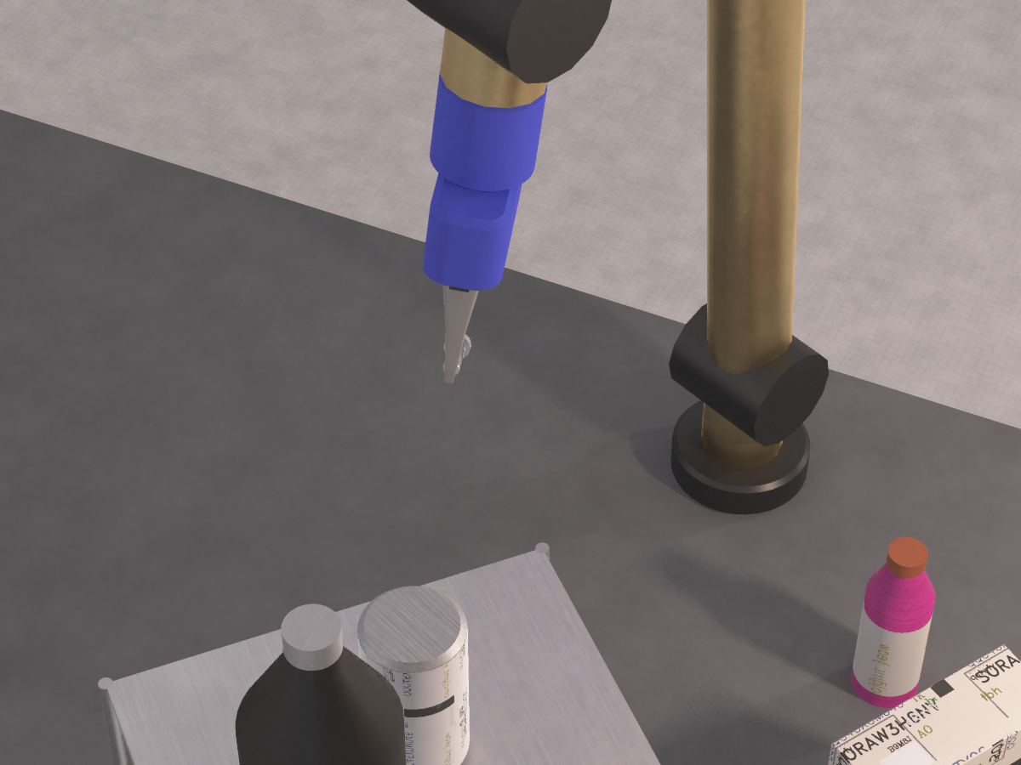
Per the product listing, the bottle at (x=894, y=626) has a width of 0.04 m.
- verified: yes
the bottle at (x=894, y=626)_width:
0.04 m
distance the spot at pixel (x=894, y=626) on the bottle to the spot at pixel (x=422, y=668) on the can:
0.42 m
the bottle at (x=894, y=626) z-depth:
1.44 m
